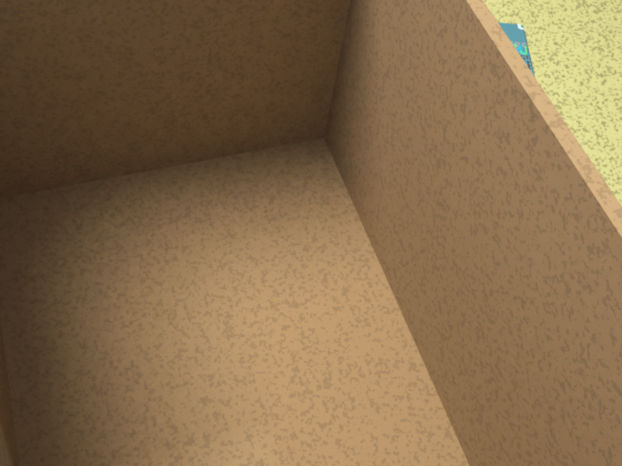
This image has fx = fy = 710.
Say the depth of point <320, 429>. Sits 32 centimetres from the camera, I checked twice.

It's 32 centimetres away.

